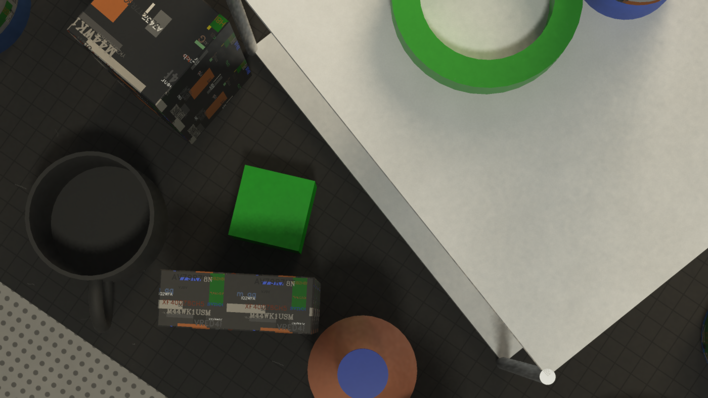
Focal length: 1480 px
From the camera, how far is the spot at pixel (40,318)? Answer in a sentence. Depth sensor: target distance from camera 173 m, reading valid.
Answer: About 173 cm, going by the photo. Is 173 m a typo?
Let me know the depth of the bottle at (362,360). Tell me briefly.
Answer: Depth: 86.9 cm.
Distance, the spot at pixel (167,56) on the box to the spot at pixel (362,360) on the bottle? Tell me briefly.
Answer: Roughly 22.1 cm in a straight line.
